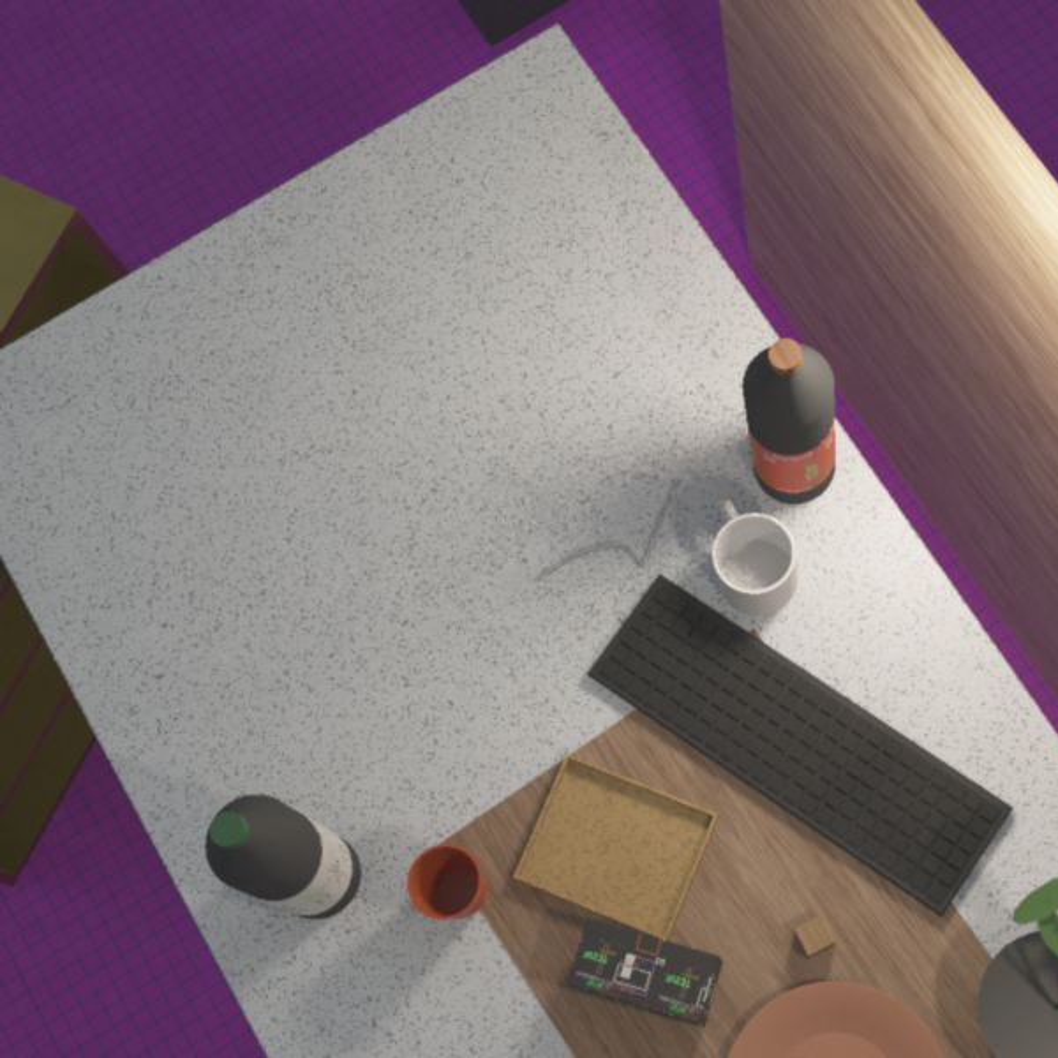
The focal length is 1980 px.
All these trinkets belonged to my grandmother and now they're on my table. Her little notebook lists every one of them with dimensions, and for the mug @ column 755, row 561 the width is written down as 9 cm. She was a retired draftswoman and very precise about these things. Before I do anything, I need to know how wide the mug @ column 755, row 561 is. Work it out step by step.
Real size ≈ 9.0 cm (from the question)
No estimate is needed, so the answer is 9.0 cm.
